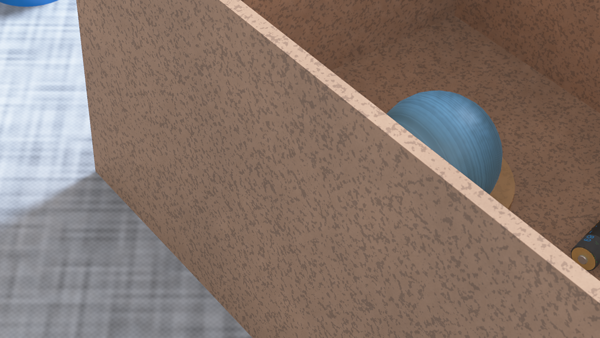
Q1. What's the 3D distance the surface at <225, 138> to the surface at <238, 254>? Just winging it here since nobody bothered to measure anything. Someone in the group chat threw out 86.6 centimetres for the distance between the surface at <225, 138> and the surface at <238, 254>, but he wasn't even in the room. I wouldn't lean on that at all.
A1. 6 centimetres

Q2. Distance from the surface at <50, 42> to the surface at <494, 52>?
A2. 26.6 centimetres

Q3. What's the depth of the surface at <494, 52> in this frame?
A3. 69.2 centimetres

